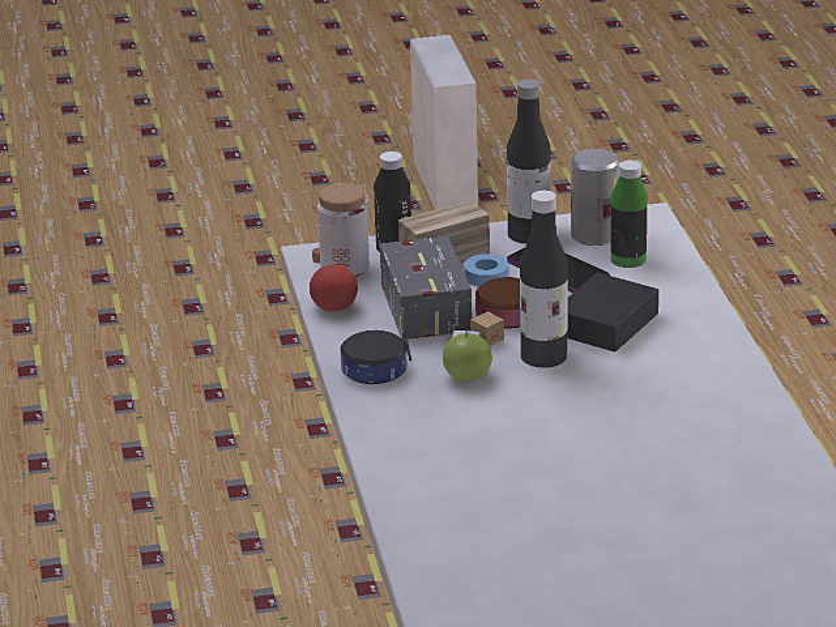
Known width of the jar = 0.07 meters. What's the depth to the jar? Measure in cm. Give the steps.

True size: about 7.0 cm, as given
Endpoints: (319, 230), (368, 229)
Size in pixels = sqrt((368 - 319)^2 + (230 - 229)^2) = 49 px
Focal length: about 2500 px
Depth = focal length * true size / size in pixels = 2500 * 7.0 / 49 = 357.1 cm
